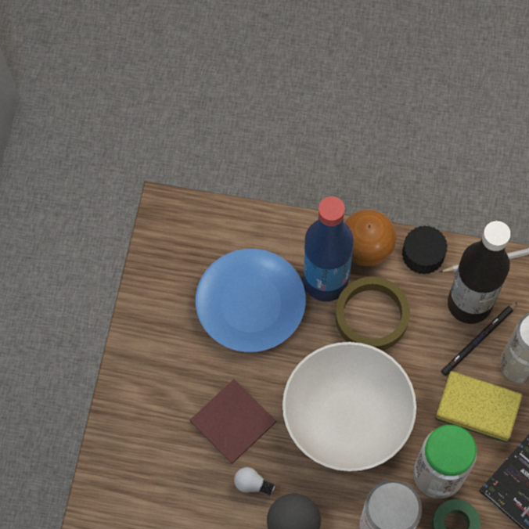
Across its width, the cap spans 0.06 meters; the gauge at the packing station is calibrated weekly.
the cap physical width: 0.06 meters.
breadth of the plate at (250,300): 0.15 meters.
